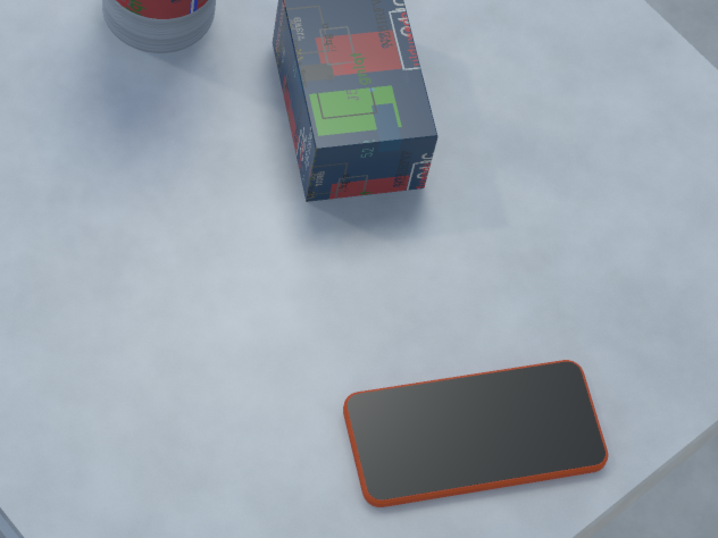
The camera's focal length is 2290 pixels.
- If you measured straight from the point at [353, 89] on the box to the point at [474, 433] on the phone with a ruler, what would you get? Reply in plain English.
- They're about 0.23 m apart.
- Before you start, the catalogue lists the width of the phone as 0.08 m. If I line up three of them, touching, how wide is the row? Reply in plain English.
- It works out to 0.24 m.
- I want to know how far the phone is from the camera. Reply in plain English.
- The depth is 1.51 m.
